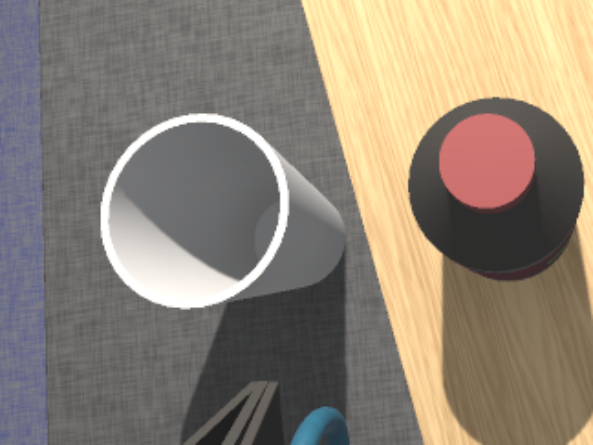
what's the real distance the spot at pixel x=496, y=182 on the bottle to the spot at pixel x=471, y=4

Roughly 17.8 centimetres

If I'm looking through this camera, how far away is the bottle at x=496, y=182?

Roughly 21.9 centimetres

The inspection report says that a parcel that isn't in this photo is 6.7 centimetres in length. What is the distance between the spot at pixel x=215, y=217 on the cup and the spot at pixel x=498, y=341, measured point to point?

Roughly 14.2 centimetres

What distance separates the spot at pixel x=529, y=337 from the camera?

Roughly 33.6 centimetres

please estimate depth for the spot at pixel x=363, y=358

Roughly 36.2 centimetres

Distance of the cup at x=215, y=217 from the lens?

Roughly 34.8 centimetres

